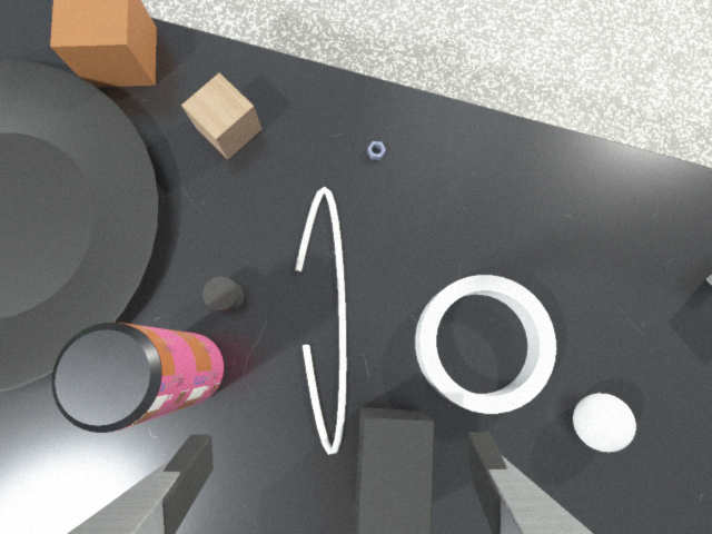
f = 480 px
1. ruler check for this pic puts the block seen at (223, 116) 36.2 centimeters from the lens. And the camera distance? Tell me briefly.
It's 36.2 centimeters away.
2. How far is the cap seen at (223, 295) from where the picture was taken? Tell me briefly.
35.2 centimeters from the camera.
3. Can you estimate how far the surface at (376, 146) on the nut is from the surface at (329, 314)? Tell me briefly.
It comes to 14.3 centimeters.
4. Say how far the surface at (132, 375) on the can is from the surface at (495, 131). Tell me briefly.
Straight line: 32.8 centimeters.
